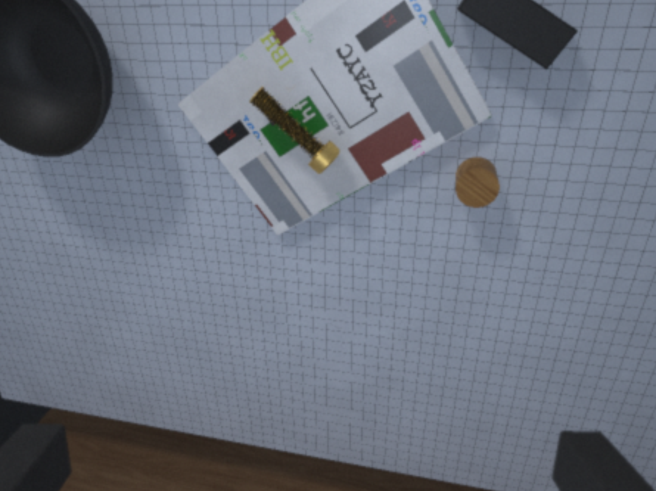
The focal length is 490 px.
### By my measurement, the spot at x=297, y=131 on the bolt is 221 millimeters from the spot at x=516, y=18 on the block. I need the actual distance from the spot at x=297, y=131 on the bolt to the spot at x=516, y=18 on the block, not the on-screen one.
221 millimeters

